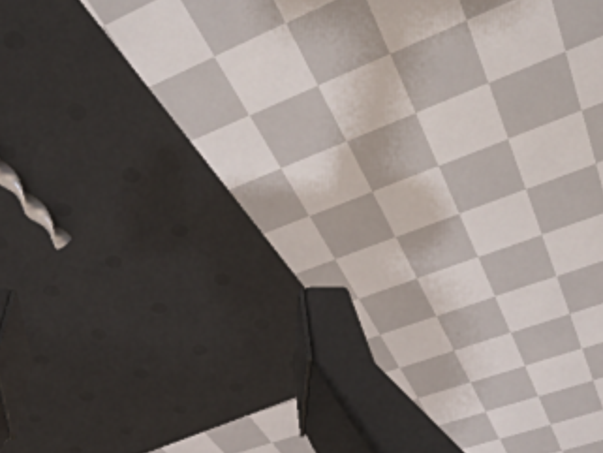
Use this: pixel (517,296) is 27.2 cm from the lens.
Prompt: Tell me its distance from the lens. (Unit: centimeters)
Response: 27.2 cm.

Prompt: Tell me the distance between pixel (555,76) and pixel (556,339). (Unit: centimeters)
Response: 10.9 cm.

